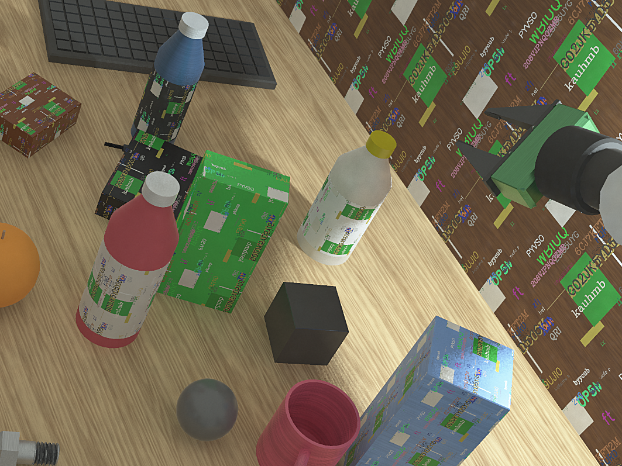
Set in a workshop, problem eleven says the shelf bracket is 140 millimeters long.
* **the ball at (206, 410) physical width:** 55 millimeters
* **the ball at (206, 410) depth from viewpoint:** 901 millimeters
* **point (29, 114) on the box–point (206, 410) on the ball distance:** 407 millimeters
